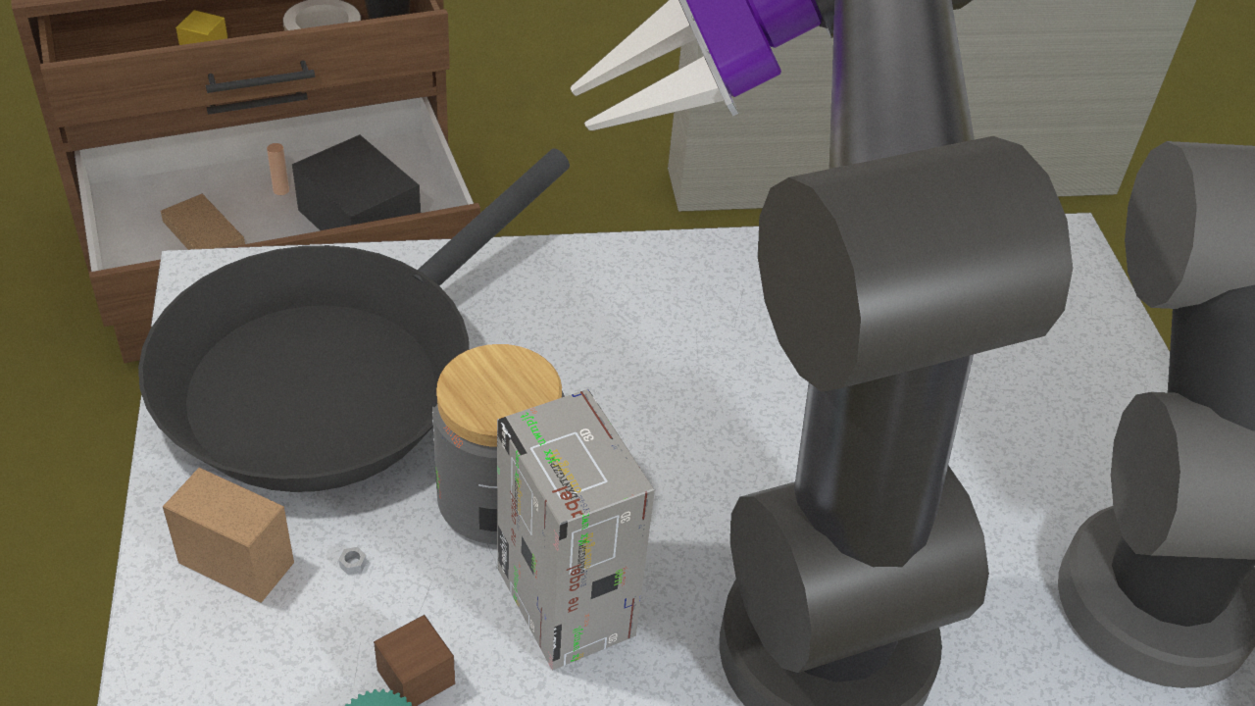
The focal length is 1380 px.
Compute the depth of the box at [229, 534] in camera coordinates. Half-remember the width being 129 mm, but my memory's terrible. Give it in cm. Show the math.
Real size ~ 9.4 cm
Endpoints: (166, 503), (292, 564)
Apparent size = sqrt((292 - 166)**2 + (564 - 503)**2) = 140 px
Distance = focal length * real size / apparent size = 1380 * 9.4 / 140 = 92.7 cm
